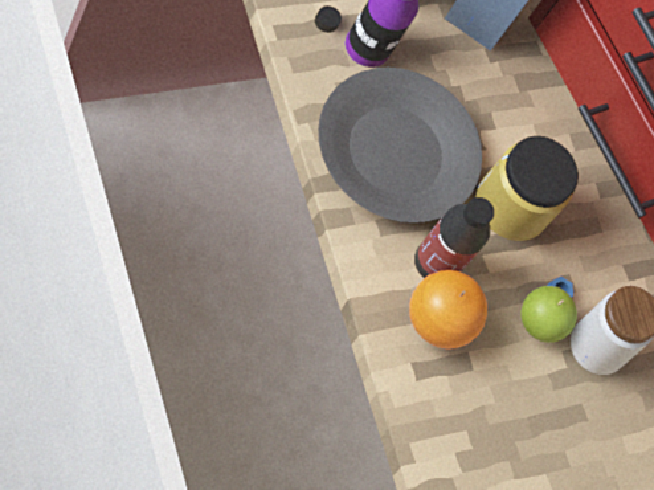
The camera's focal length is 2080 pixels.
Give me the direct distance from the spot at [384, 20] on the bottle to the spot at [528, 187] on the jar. roughly 0.8 feet
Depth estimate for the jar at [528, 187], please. roughly 7.3 feet
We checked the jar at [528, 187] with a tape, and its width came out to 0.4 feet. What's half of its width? 0.2 feet
